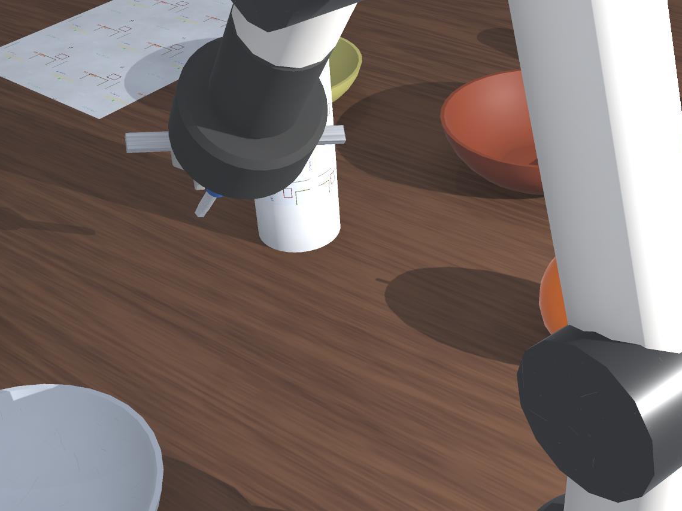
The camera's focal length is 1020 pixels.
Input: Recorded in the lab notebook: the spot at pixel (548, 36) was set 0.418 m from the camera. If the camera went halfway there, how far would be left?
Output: That would be 0.209 m.
